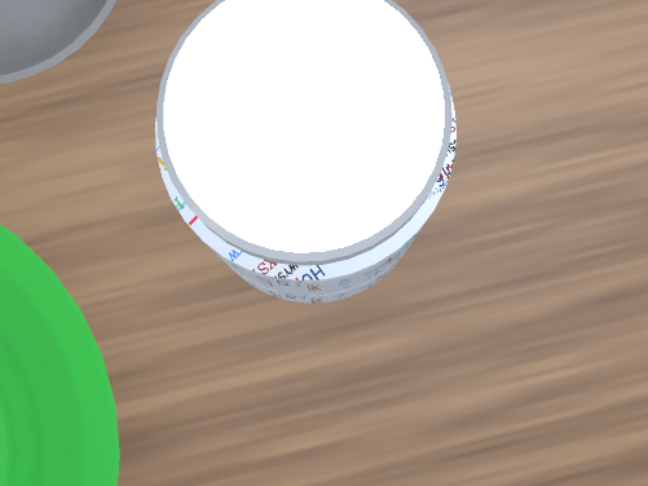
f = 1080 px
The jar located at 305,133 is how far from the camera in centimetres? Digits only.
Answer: 26.6
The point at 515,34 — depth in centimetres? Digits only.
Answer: 40.5
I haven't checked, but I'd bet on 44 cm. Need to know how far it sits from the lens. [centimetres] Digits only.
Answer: 40.5
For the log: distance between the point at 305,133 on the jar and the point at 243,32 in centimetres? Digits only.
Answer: 3
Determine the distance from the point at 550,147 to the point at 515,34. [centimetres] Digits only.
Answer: 4.5
